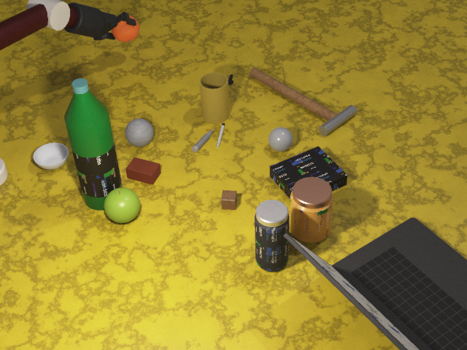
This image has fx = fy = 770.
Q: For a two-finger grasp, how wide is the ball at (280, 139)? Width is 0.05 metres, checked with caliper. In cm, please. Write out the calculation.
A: Actual size ≈ 5.0 cm (given)
Answer: 5.0 cm
